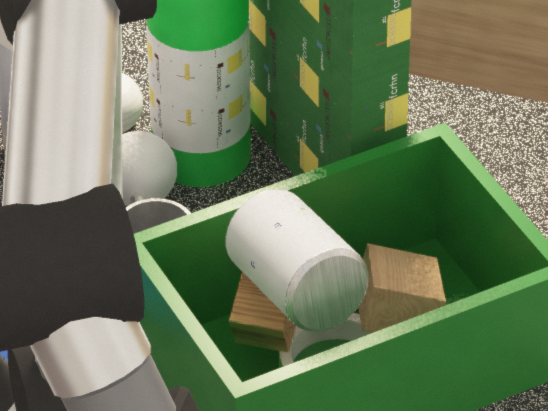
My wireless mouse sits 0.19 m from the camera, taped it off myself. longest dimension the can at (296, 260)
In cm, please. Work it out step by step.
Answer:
Distance from the camera ≈ 238.4 cm
Opposite edges: (242, 205), (351, 314)
Span in pixels = √((351 − 242)² + (314 − 205)²) = 154 px
Focal length ≈ 3010 px
True span = distance from the camera × span in pixels ÷ focal length = 238.4 × 154 ÷ 3010 = 12.2 cm
